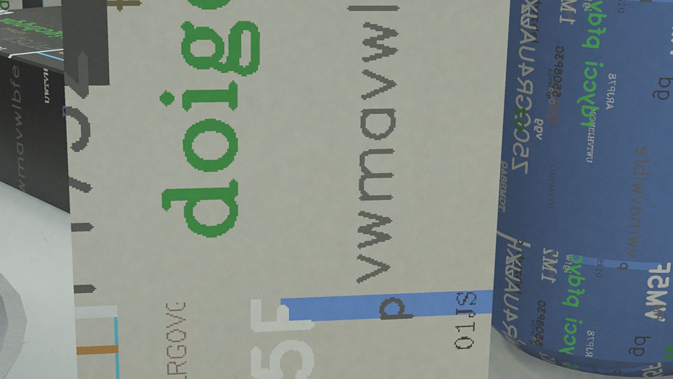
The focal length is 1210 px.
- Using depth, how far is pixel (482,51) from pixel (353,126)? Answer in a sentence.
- Pixel (482,51) and pixel (353,126) are 2.2 cm apart.
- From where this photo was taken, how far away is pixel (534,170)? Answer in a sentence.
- The depth at pixel (534,170) is 24.3 cm.
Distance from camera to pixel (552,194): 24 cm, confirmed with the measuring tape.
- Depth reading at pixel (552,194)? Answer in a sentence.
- The range from the camera to pixel (552,194) is 24 cm.
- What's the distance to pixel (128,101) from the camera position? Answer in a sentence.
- Pixel (128,101) is at a depth of 17.5 cm.
